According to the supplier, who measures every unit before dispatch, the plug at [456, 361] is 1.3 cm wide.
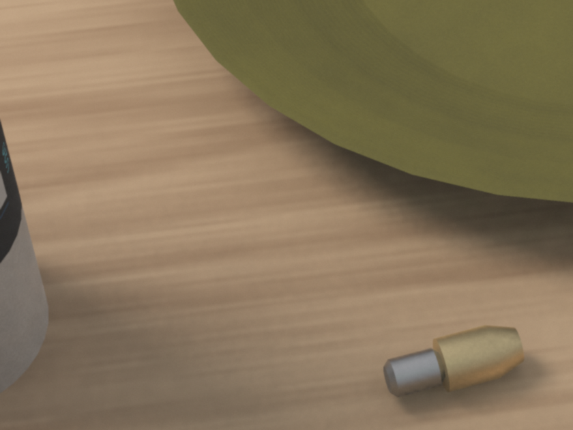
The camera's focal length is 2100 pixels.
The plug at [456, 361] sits 49.3 cm from the camera.
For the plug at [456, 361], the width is 1.3 cm.
